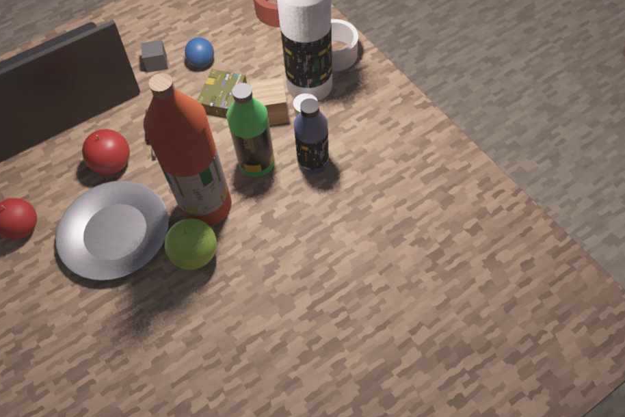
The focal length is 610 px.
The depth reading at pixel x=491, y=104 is 2.07 metres.
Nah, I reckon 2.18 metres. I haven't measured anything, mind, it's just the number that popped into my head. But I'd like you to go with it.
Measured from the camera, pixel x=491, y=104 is 2.07 metres away.
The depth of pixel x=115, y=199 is 1.054 metres.
